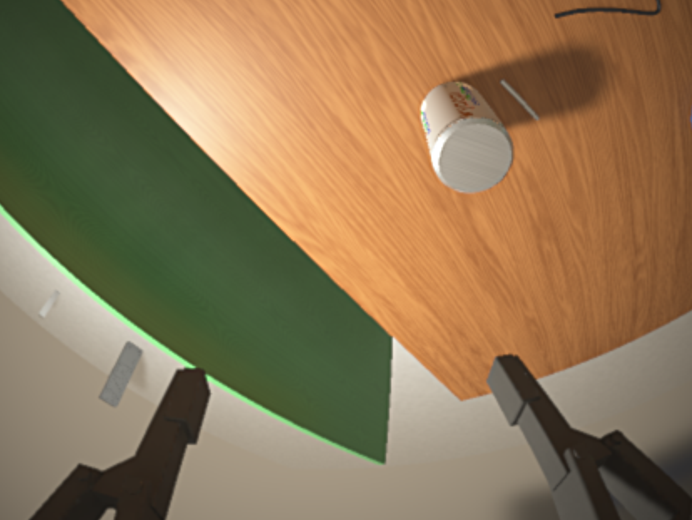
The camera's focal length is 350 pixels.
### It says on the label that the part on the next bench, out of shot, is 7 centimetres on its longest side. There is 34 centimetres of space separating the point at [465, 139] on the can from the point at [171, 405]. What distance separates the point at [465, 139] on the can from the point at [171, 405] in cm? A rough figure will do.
34 centimetres

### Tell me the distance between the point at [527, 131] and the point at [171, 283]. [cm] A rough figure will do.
approximately 73 centimetres

